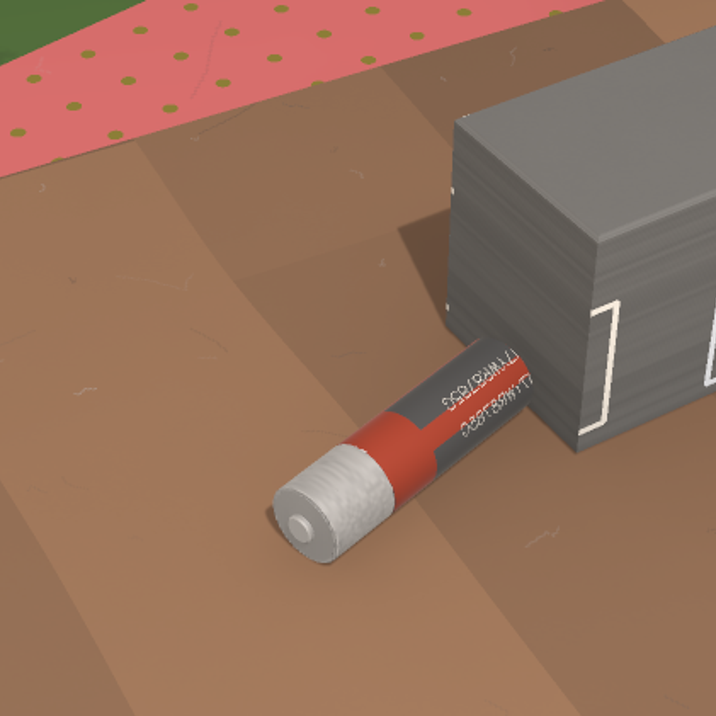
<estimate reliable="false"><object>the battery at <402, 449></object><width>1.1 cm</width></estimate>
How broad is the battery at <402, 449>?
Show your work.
Depth: about 33.5 cm
Opposite edges: (378, 414), (429, 482)
Span in pixels = sqrt((429 - 378)^2 + (482 - 414)^2) = 85 px
Focal length: about 2060 px
Physical span = depth * span in pixels / focal length = 33.5 * 85 / 2060 = 1.4 cm
